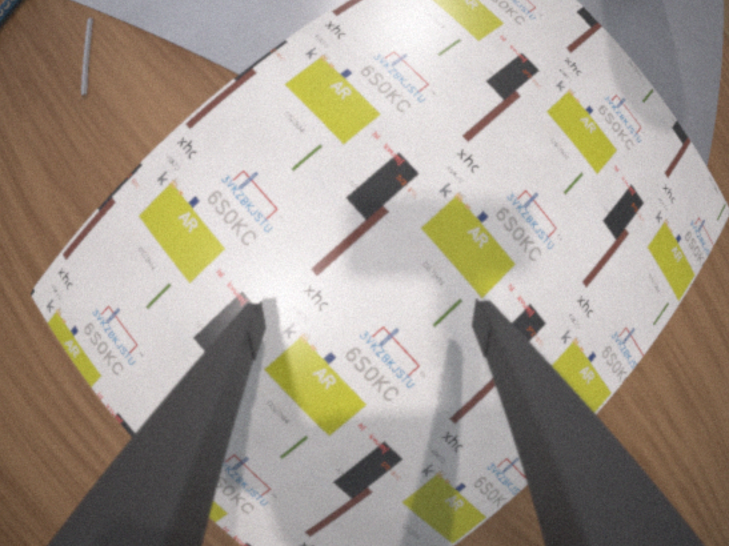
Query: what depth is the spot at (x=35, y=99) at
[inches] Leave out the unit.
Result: 5.3
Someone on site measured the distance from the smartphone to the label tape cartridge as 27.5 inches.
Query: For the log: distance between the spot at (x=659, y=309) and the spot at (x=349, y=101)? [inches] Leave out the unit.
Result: 6.6
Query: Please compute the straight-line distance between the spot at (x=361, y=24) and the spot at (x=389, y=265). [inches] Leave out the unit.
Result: 4
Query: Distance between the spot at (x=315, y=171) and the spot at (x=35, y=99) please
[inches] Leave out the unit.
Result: 6.1
